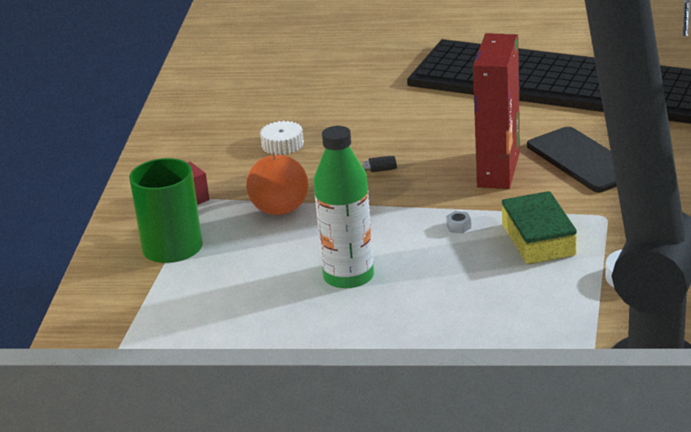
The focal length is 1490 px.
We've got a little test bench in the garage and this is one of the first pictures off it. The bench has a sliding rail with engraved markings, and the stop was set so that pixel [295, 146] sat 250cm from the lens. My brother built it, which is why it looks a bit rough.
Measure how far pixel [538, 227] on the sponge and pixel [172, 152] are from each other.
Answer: 69.3cm
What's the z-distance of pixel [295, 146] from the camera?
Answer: 250cm
